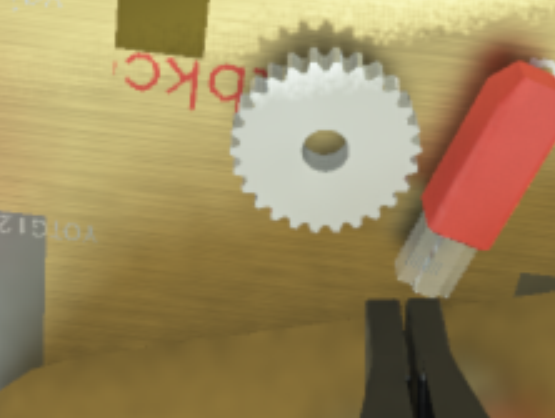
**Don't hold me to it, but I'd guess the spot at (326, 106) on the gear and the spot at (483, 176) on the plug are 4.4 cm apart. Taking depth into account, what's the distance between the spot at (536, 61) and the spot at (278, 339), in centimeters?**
approximately 8.2 cm

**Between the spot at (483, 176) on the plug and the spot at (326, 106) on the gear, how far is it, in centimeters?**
approximately 3.3 cm

